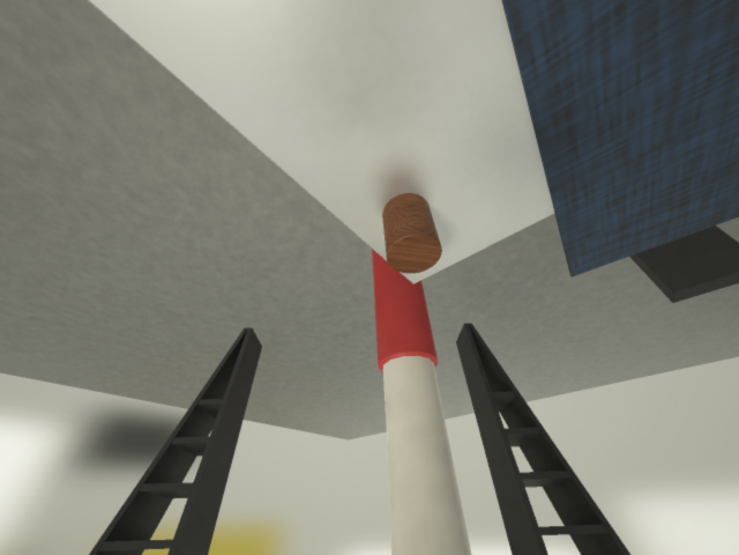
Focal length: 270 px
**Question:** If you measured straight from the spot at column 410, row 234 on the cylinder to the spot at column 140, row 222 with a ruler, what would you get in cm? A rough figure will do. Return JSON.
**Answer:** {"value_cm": 162}

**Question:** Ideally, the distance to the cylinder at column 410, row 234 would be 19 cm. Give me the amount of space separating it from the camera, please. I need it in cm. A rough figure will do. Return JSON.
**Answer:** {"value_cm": 18}

